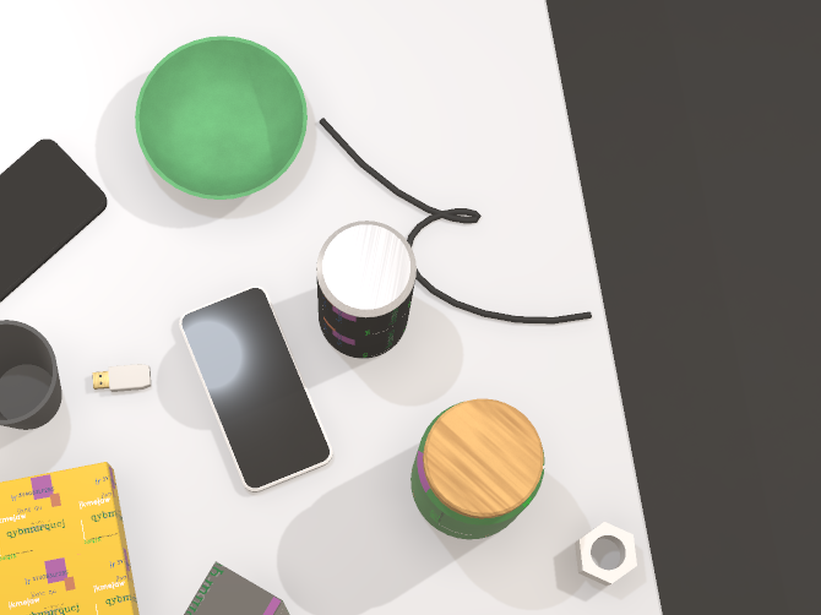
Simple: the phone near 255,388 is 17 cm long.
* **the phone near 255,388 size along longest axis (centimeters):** 17
